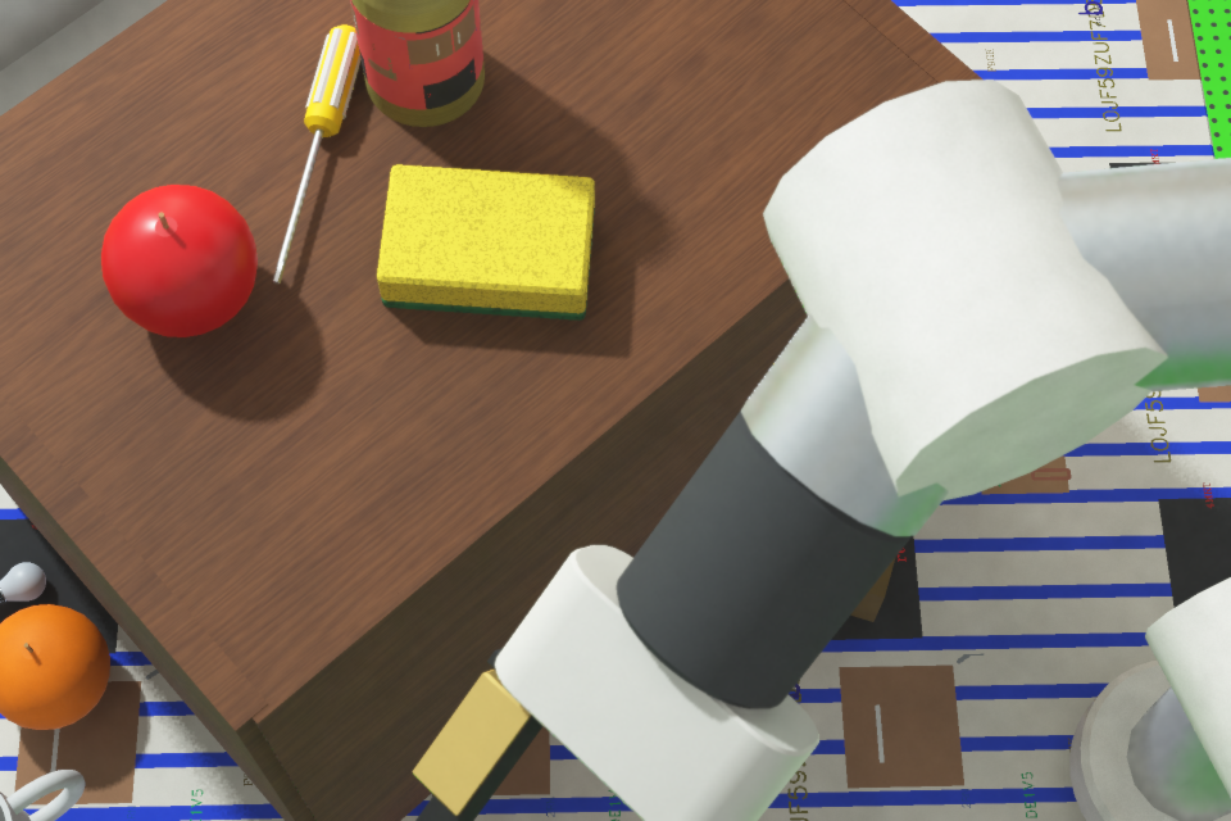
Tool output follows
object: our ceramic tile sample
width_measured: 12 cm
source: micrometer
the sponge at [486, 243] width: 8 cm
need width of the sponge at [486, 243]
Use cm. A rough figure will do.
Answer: 8
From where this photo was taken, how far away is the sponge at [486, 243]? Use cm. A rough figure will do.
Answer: 107
